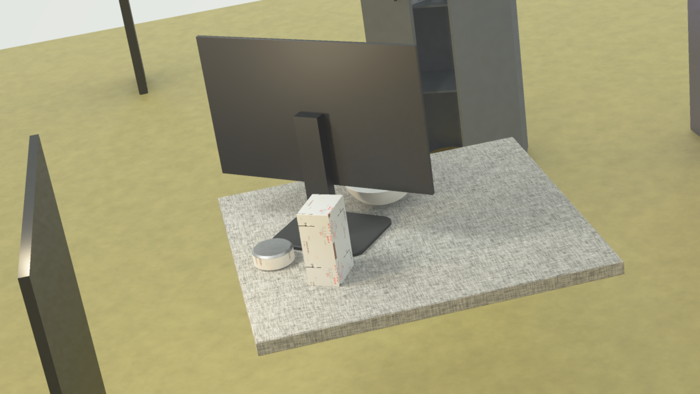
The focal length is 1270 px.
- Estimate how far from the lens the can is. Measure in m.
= 2.56
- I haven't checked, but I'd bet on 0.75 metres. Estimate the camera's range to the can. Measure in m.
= 2.56
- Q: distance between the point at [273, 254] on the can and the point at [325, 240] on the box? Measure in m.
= 0.17
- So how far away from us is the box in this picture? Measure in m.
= 2.44
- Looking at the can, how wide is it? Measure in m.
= 0.08
